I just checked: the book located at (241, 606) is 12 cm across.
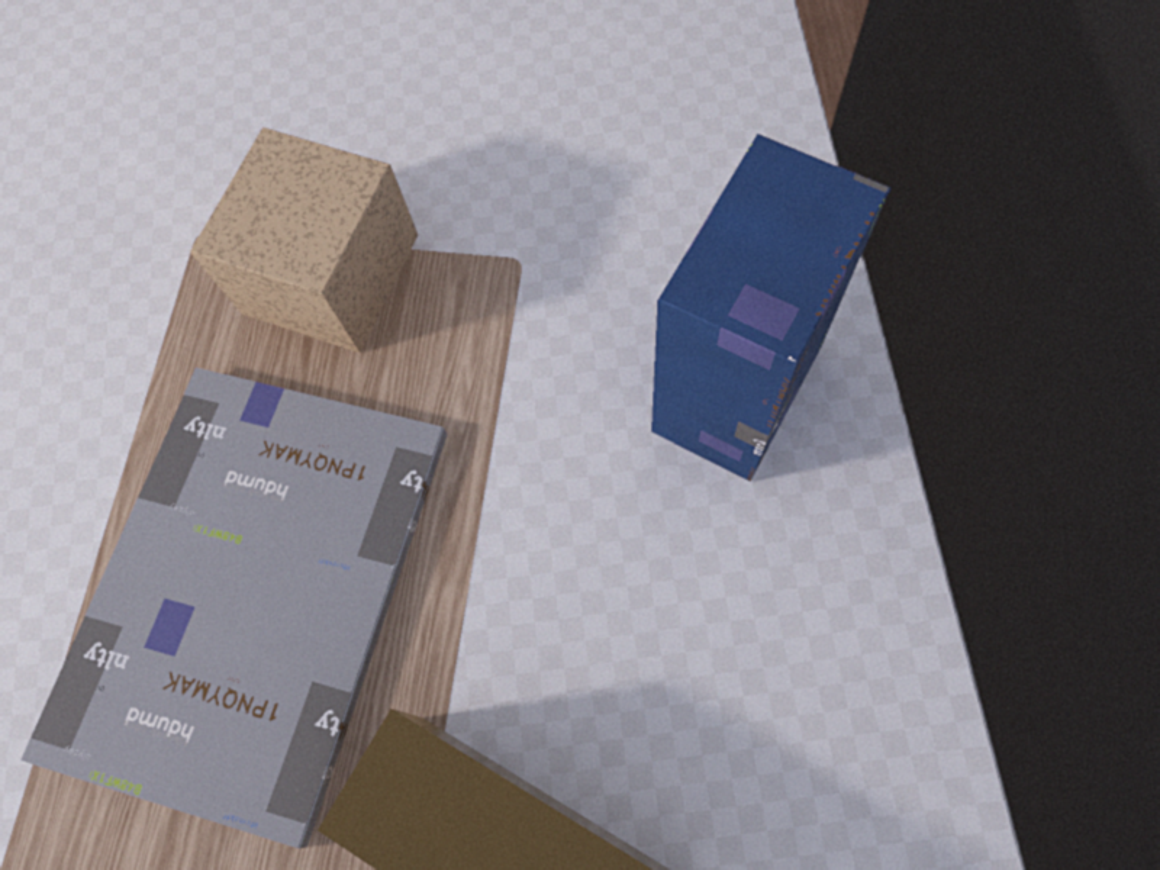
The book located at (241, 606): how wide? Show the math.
Actual span = 12.0 cm (from the question)
So the width is 12.0 cm.
